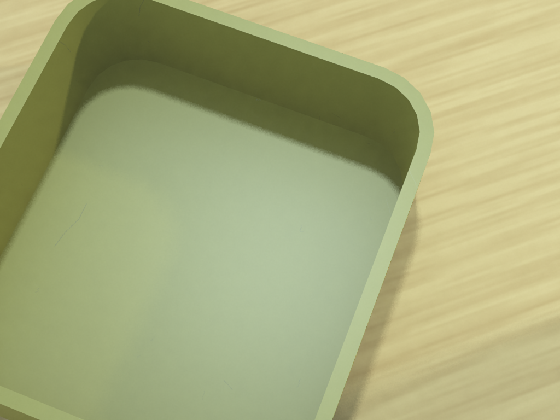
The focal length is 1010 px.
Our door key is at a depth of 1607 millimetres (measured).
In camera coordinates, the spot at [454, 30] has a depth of 453 millimetres.
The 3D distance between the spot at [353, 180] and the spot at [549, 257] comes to 86 millimetres.
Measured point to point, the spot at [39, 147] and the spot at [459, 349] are 186 millimetres apart.
